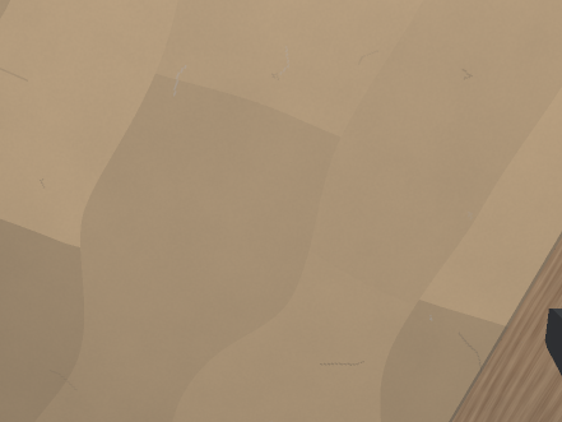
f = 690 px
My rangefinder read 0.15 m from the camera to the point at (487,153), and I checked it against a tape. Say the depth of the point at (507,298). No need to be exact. 0.16 m
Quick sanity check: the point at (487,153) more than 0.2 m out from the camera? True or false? False
